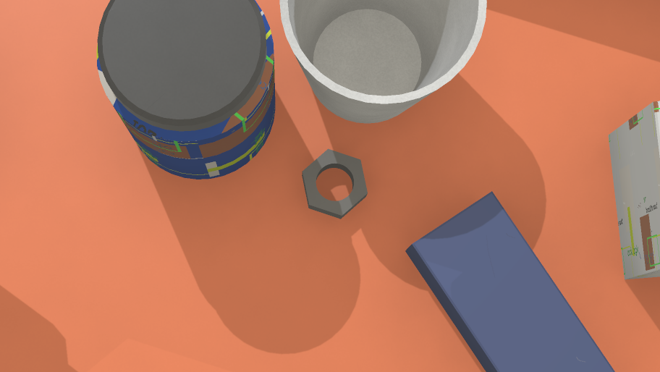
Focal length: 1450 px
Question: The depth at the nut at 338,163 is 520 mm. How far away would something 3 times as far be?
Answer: 1560 mm

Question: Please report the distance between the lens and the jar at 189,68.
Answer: about 426 mm

